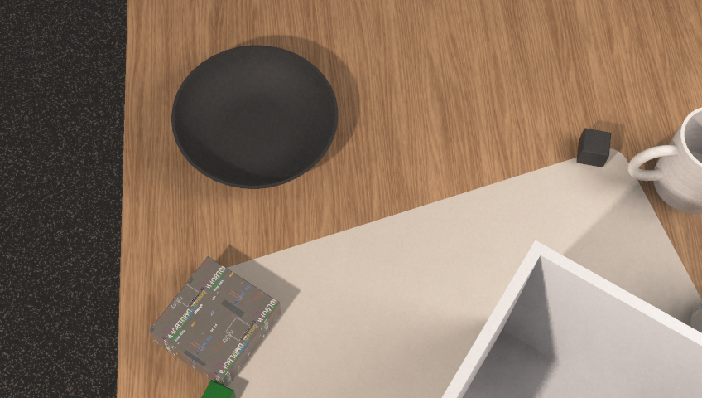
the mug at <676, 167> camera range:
894 millimetres
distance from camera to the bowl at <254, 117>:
961 millimetres
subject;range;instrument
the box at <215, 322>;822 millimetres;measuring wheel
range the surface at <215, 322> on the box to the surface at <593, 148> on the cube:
373 millimetres
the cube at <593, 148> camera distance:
911 millimetres
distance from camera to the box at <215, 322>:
822 millimetres
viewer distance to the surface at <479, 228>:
899 millimetres
